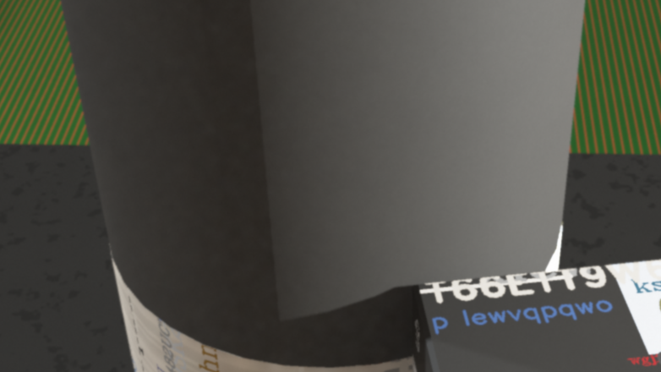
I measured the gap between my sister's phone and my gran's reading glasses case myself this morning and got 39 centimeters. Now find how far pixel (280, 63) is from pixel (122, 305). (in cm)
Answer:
~8 centimeters
